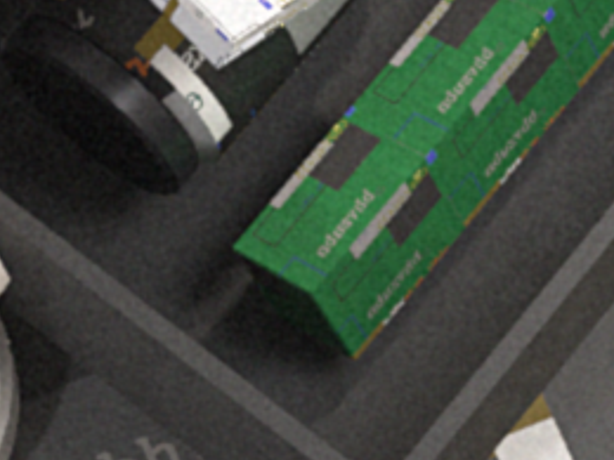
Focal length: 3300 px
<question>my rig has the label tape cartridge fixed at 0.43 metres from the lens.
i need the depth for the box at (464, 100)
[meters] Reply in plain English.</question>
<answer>The distance between the lens and the box at (464, 100) is 1.143 metres.</answer>
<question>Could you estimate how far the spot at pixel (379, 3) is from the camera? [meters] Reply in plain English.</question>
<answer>The depth of the spot at pixel (379, 3) is 1.214 metres.</answer>
